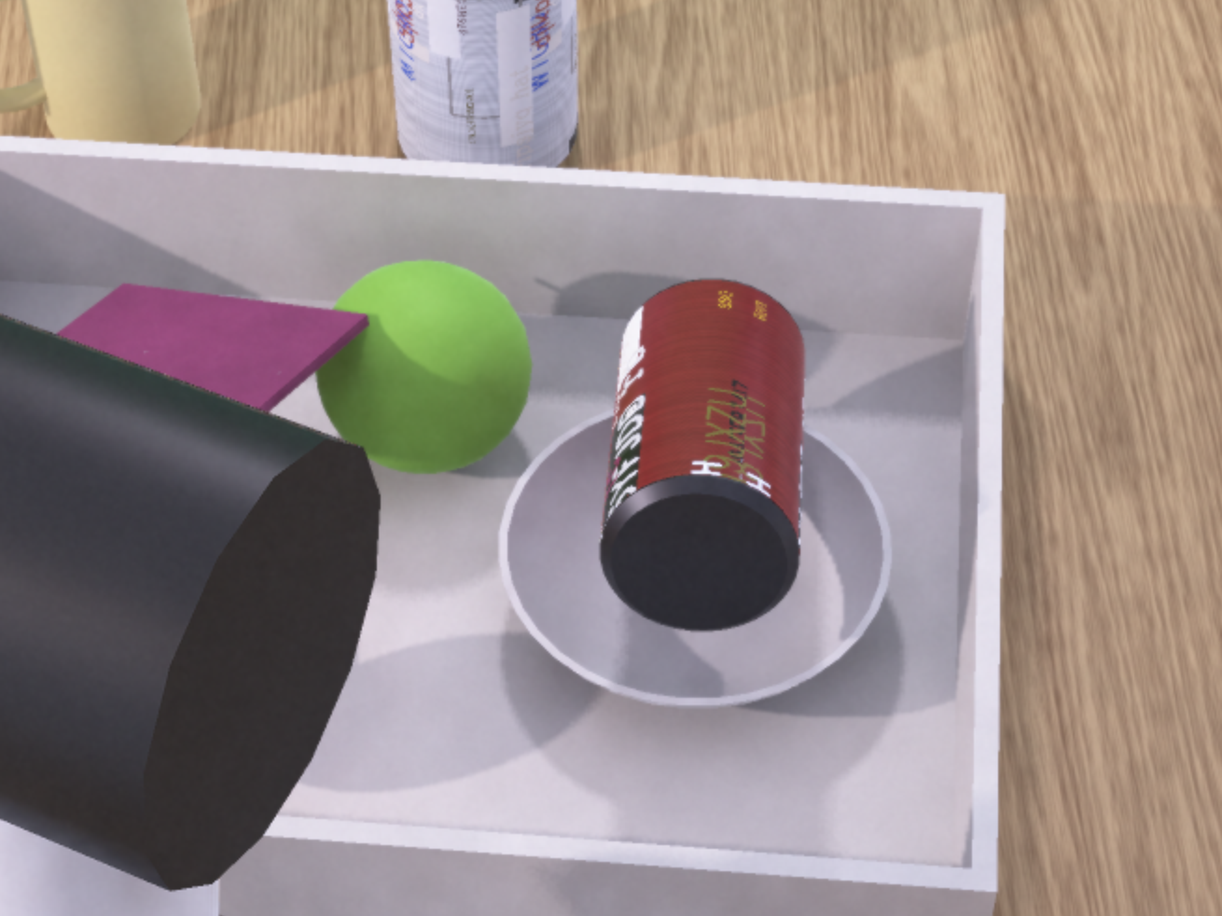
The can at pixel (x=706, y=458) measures 6.4 centimetres across.
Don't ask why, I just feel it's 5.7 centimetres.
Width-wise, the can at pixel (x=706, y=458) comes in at 6.4 centimetres.
